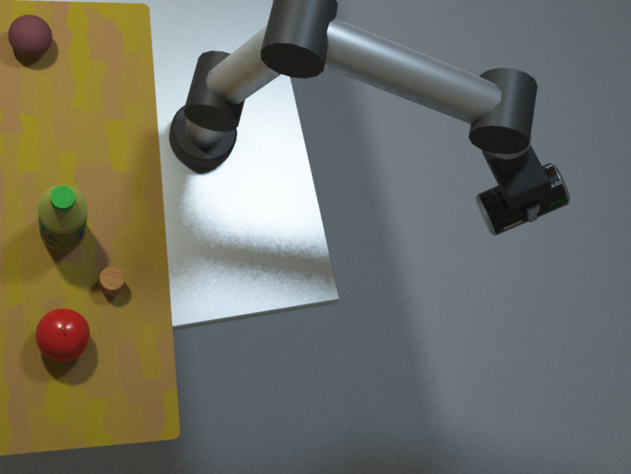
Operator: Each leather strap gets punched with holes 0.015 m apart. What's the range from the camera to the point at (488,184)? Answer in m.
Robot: 2.47 m
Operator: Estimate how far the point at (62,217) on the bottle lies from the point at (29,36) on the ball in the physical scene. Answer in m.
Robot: 0.3 m
